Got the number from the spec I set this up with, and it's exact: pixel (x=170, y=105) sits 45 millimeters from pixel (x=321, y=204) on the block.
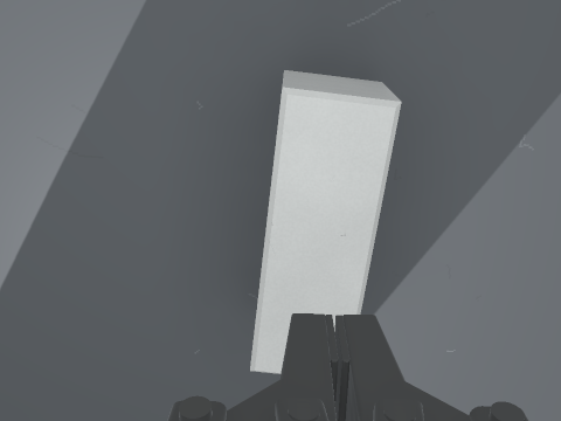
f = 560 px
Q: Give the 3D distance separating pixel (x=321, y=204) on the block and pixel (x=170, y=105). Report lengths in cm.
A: 4.5 centimetres.
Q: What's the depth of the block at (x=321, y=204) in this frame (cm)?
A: 10.9 centimetres.
